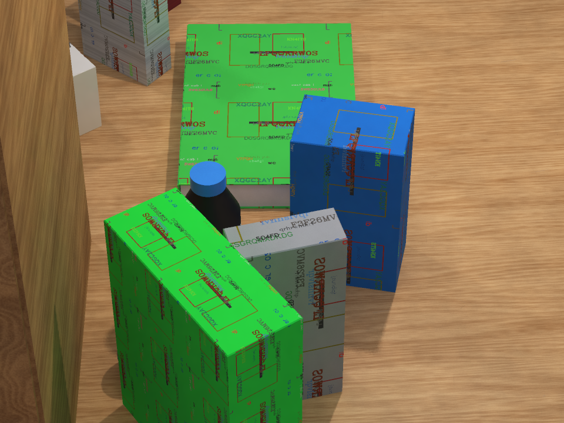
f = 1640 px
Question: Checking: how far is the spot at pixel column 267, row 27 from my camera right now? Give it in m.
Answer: 1.68 m.

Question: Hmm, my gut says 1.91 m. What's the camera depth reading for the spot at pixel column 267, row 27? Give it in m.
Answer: 1.68 m.

